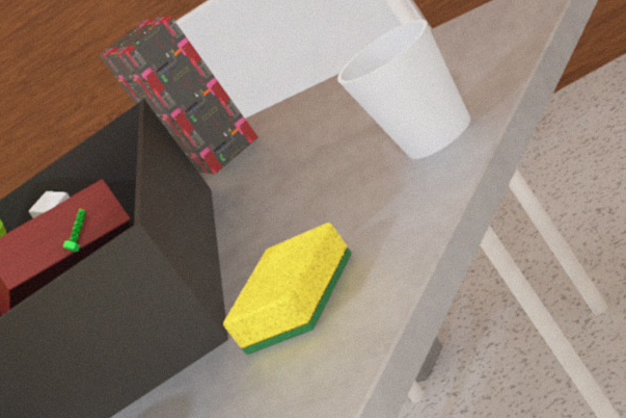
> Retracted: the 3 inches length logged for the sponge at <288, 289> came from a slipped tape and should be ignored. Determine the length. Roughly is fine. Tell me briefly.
around 5 inches
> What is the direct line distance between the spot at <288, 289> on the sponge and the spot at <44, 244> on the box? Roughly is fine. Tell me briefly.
Straight line: 14 inches.
